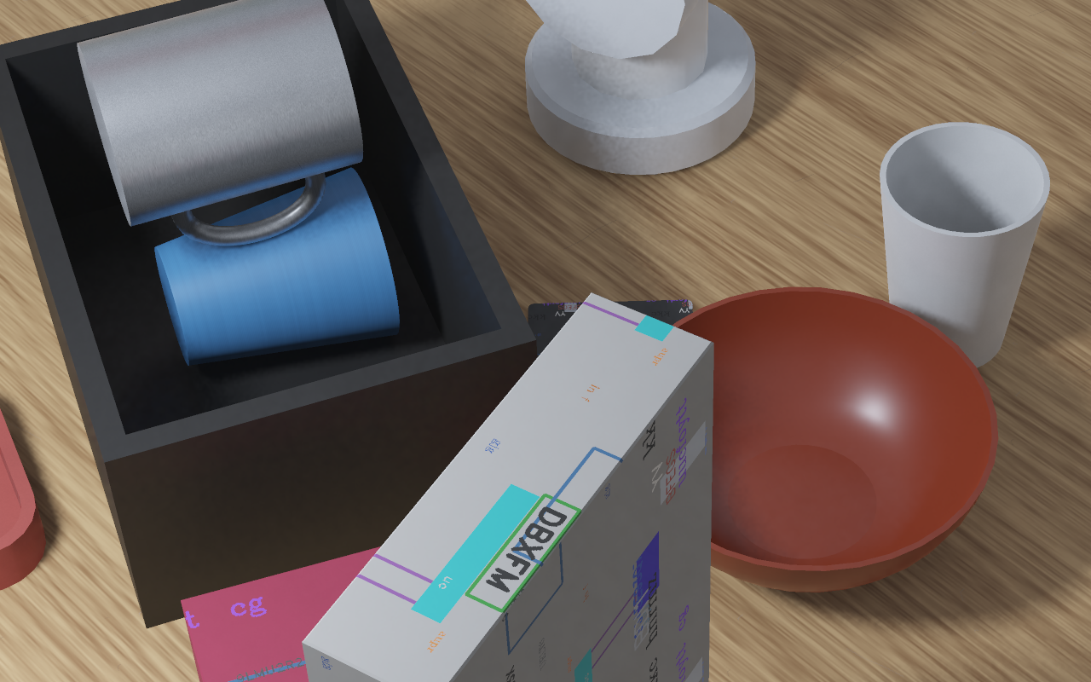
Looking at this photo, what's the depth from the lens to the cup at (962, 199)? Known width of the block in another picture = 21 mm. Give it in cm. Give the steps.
Real span ≈ 7.4 cm
Opposite edges: (883, 215), (1027, 260)
Apparent span = √((1027 − 883)² + (260 − 215)²) = 151 px
Focal length ≈ 2510 px
Depth = focal length × real span / apparent span = 2510 × 7.4 / 151 = 123.0 cm
